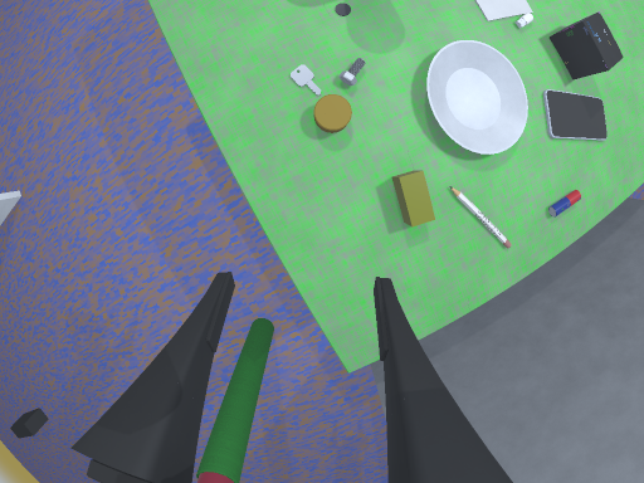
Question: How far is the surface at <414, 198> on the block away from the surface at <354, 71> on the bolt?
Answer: about 165 millimetres

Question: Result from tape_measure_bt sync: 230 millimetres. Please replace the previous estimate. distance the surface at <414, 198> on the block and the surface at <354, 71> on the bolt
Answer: 230 millimetres

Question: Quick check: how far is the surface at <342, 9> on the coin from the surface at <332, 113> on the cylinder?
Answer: about 213 millimetres

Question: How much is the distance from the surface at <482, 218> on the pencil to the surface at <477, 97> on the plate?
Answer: about 225 millimetres

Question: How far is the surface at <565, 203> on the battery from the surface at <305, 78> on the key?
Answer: about 570 millimetres

